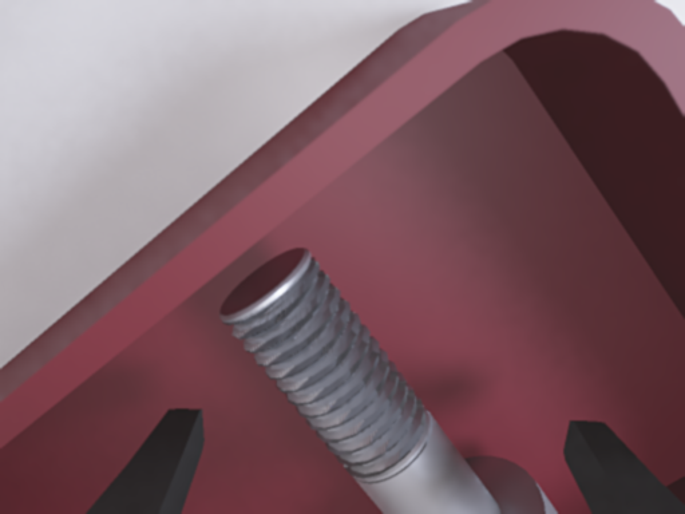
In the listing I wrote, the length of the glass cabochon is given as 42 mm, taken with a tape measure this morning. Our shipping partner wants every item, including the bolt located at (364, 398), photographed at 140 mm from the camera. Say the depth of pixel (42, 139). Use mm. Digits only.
111
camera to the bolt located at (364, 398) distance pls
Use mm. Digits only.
98
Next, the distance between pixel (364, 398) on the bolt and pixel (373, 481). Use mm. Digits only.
18
